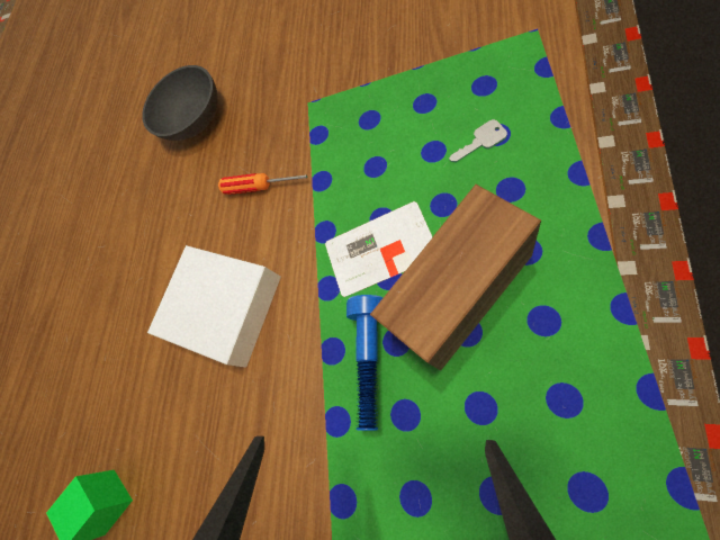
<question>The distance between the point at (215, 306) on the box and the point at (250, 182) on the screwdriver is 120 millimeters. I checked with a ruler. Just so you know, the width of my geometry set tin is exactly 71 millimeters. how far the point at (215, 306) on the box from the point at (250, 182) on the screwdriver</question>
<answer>120 millimeters</answer>
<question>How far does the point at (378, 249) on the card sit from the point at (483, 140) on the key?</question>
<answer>121 millimeters</answer>
